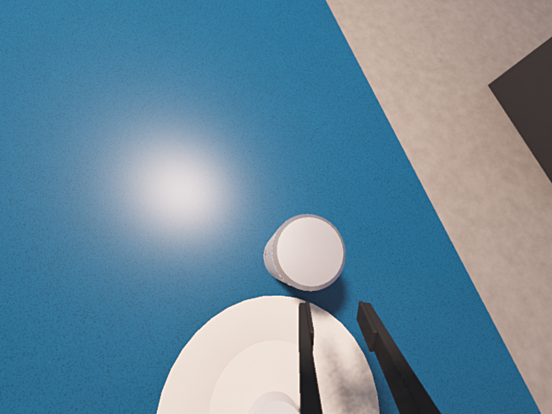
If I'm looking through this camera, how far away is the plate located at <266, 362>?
approximately 10.6 in
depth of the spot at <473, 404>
approximately 11.3 in
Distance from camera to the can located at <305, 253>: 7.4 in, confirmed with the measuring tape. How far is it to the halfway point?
3.7 in
